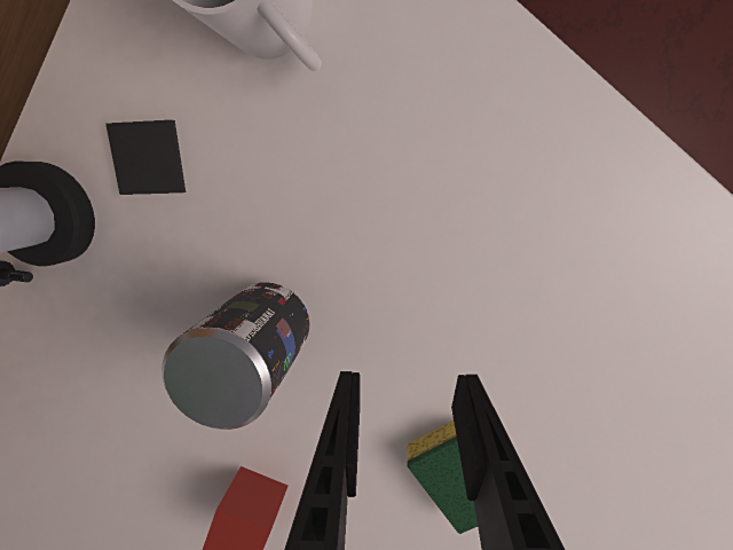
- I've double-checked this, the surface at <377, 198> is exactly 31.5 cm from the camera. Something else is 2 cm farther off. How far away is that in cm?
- 33.5 cm
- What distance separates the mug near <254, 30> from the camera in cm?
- 24.1 cm
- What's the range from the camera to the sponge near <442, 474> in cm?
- 34.3 cm
